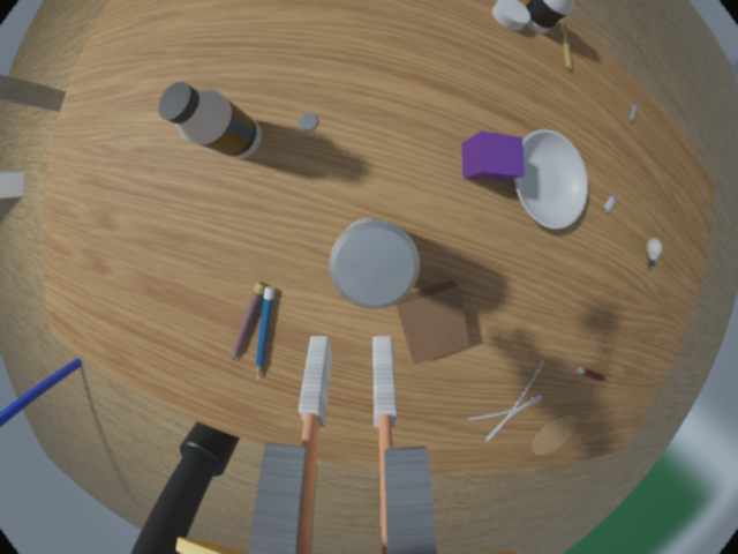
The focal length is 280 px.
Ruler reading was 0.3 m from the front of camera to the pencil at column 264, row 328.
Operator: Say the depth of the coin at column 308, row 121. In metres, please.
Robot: 0.258
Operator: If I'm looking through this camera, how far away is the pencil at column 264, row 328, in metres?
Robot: 0.3
